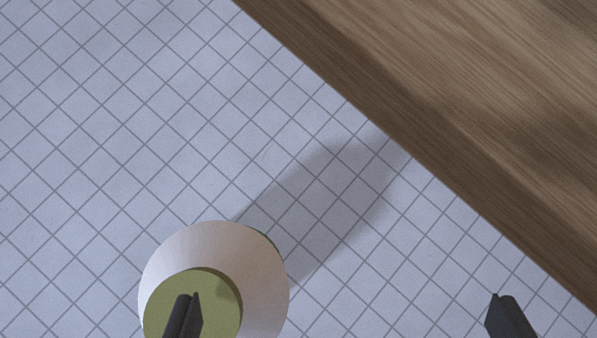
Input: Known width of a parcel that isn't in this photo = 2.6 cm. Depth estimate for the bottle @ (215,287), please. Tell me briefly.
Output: About 12.5 cm from the camera.
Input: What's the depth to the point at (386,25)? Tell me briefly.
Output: Somewhere near 36.8 cm.
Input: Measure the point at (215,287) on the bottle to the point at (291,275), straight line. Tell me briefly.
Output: Roughly 16.2 cm.
